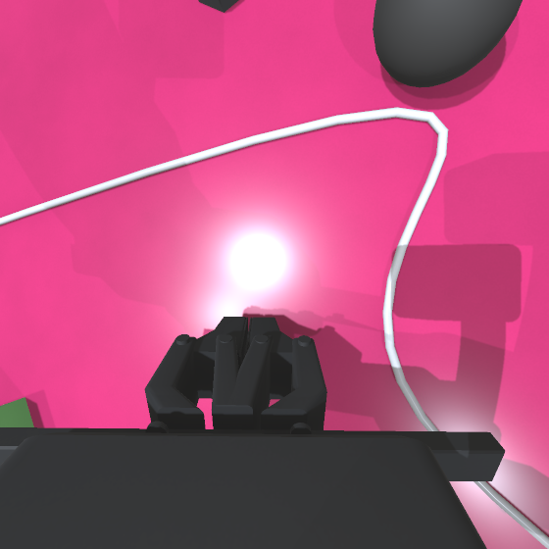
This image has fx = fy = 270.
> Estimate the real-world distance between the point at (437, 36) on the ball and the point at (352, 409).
Roughly 135 millimetres in a straight line.
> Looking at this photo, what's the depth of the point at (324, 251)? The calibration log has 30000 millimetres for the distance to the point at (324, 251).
30000 millimetres can't be right. It looks like about 120 millimetres.
